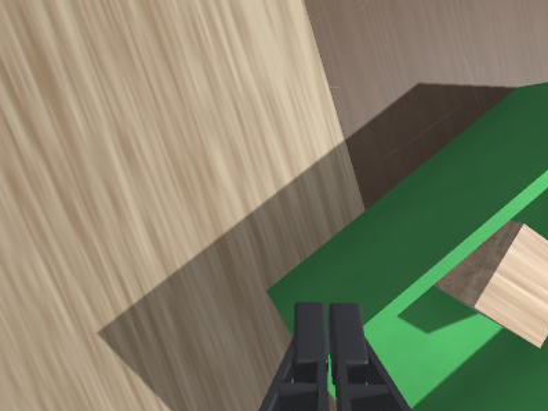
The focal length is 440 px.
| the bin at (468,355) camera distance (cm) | 26 |
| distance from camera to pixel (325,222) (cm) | 24 |
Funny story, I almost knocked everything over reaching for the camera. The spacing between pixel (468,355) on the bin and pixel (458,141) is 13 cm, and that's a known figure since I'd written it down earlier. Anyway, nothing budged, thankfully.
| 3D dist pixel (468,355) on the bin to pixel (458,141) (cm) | 13 |
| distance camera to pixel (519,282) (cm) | 21 |
